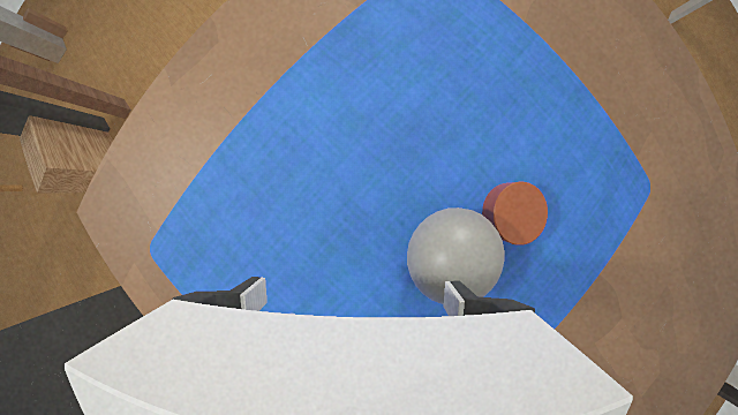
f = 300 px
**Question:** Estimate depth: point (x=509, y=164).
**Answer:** 9in.

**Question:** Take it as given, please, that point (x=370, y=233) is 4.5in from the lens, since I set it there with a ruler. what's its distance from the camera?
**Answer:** 4.5in.

